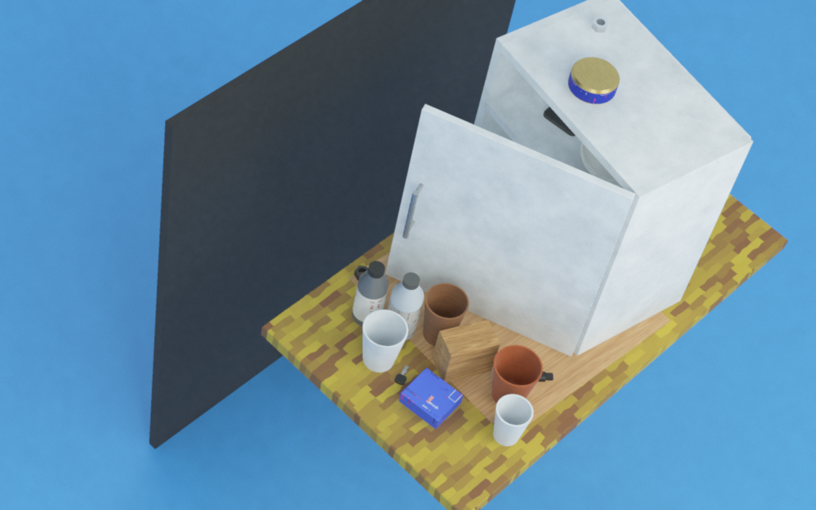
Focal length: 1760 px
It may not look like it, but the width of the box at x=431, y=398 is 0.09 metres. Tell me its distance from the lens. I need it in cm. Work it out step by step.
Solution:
True span: about 9.0 cm (from the question)
Opposite edges: (411, 383), (451, 413)
Span in the image = sqrt((451 - 411)^2 + (413 - 383)^2) = 50 px
Depth = focal length * true span / span in the image = 1760 * 9.0 / 50 = 316.8 cm
